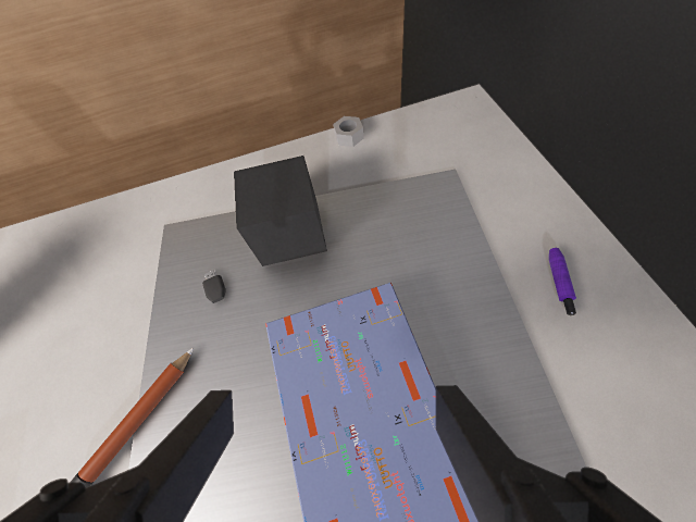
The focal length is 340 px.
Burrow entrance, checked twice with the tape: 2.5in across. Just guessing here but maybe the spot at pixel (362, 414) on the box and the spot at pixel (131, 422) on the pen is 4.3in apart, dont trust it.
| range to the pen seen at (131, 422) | 8.2in |
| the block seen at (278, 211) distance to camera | 8.8in |
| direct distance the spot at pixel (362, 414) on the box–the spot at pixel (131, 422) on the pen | 5.7in |
